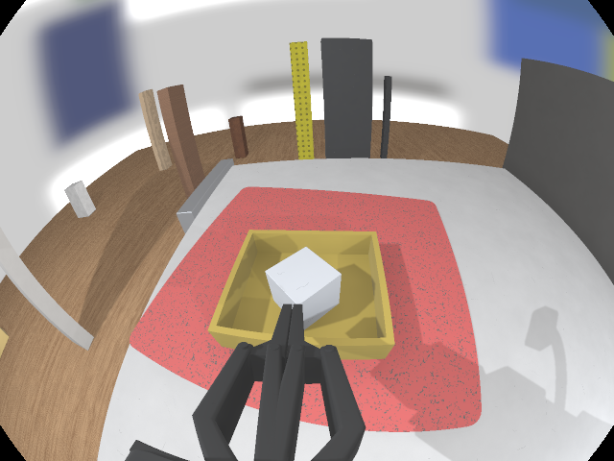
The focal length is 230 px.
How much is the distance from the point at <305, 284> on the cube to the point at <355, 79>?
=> Roughly 57.6 inches.
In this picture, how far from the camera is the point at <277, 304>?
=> Roughly 8.5 inches.
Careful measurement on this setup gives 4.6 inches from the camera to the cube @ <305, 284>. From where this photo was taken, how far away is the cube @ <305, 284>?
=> 4.6 inches.
